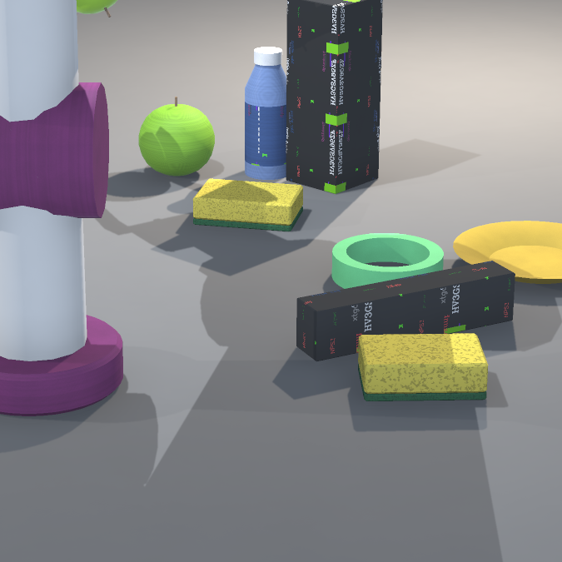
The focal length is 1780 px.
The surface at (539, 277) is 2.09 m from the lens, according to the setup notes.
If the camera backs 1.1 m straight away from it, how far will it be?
3.19 m

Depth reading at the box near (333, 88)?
2.39 m

